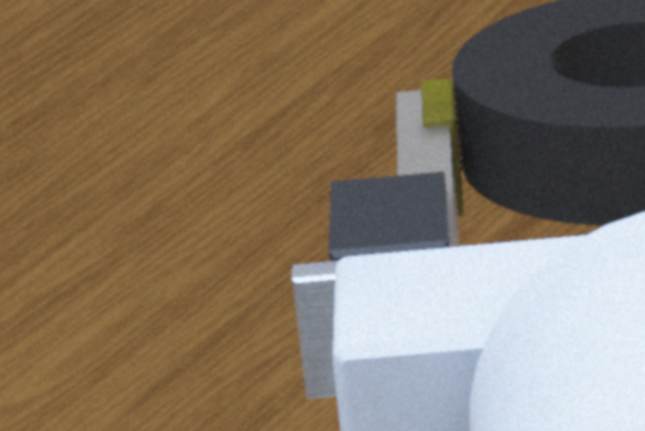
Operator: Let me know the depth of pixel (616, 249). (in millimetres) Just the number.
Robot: 467
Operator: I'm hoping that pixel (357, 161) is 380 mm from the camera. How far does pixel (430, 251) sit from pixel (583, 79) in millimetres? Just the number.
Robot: 106
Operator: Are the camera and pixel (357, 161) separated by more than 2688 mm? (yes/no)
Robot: no
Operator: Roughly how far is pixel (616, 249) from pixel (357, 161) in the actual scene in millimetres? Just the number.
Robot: 1664
